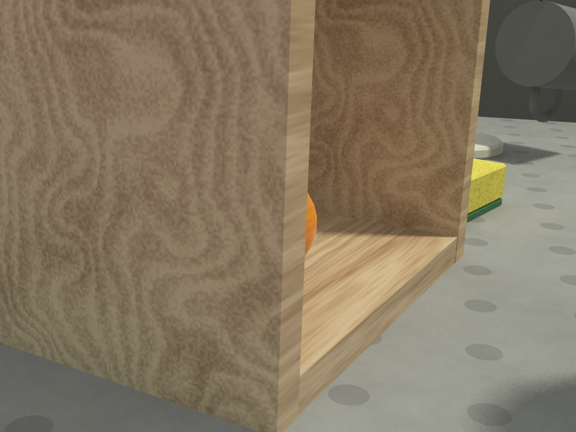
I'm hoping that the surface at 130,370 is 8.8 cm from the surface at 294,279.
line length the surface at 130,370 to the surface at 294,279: 9.2 cm
